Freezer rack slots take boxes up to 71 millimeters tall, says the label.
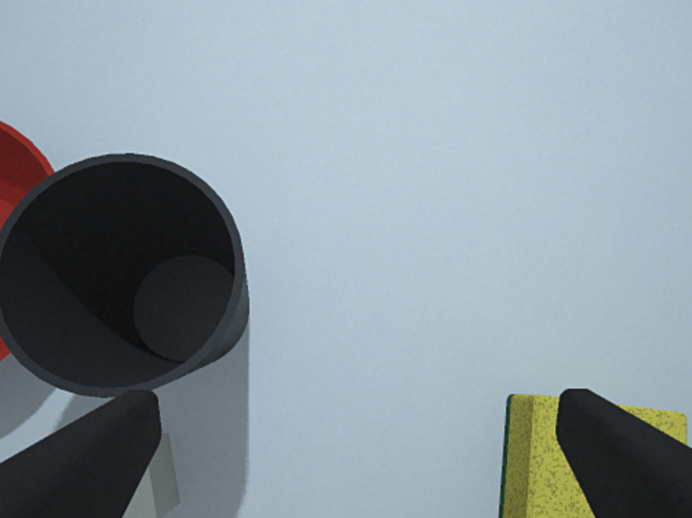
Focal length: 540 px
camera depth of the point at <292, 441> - 246 millimeters
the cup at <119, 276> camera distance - 241 millimeters
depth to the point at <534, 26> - 298 millimeters
